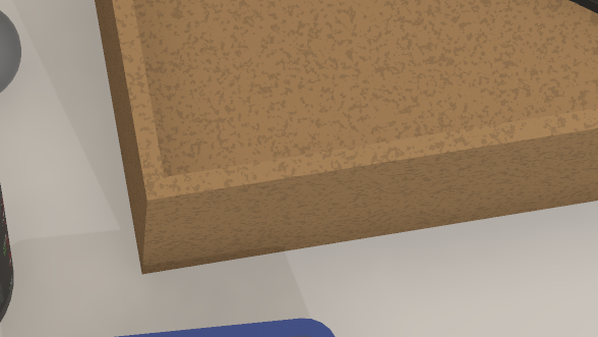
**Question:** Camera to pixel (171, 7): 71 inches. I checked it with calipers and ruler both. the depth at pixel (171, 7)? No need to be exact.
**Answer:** That's given as 71 inches.

